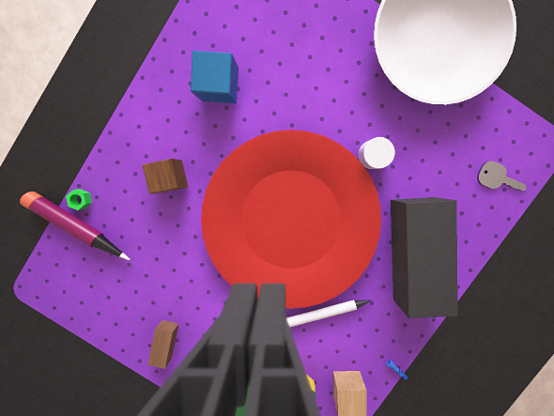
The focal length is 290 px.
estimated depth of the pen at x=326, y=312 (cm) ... 31.1
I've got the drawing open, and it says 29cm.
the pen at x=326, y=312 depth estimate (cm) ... 29
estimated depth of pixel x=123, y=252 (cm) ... 30.3
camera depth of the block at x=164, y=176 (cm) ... 26.4
